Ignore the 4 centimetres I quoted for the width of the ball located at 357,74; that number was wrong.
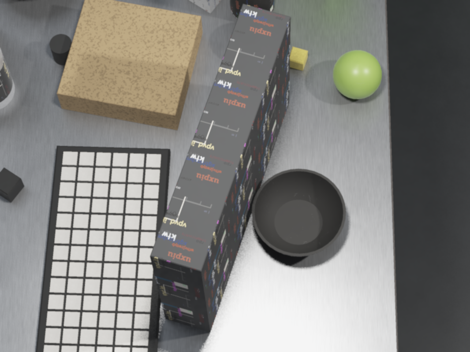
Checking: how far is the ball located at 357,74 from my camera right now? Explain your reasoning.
Real size ≈ 5.6 cm
Opposite edges: (333, 74), (381, 74)
Apparent size = 381 - 333 = 48 px
Focal length ≈ 1390 px
Depth = focal length · real size / apparent size = 1390 · 5.6 / 48 = 162.2 cm
